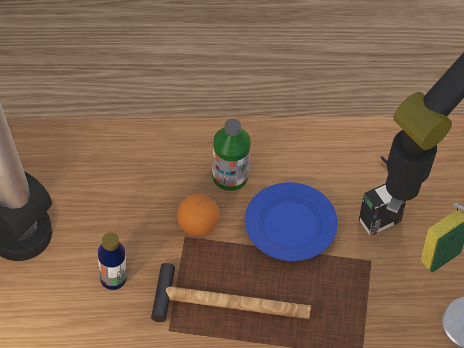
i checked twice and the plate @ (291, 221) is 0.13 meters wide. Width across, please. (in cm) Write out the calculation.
True span ~ 13.0 cm (given)
So the width is 13.0 cm.
